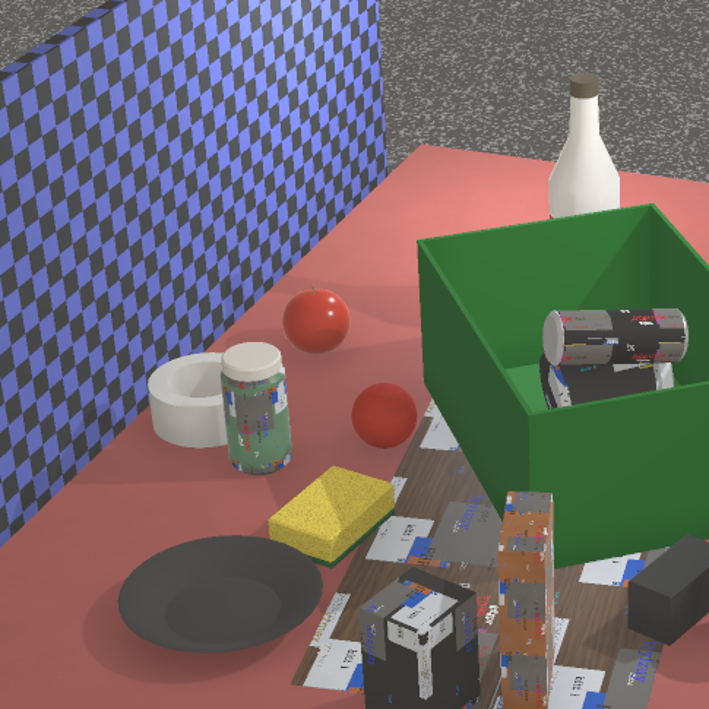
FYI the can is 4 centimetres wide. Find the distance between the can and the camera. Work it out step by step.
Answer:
Real size ≈ 4.0 cm, as given
Edges: (614, 311), (616, 363)
Apparent size = √((616 - 614)² + (363 - 311)²) = 52 px
Focal length ≈ 2170 px
Depth = focal length · real size / apparent size = 2170 · 4.0 / 52 = 166.9 cm
